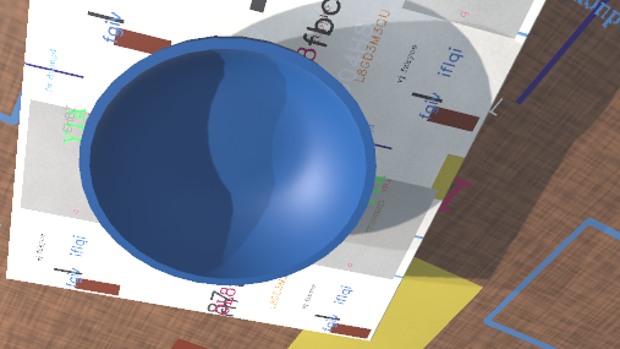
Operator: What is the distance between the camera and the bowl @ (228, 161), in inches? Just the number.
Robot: 8
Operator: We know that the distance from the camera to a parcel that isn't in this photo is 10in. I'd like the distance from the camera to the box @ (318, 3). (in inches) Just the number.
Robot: 8
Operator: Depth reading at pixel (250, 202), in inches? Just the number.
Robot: 9
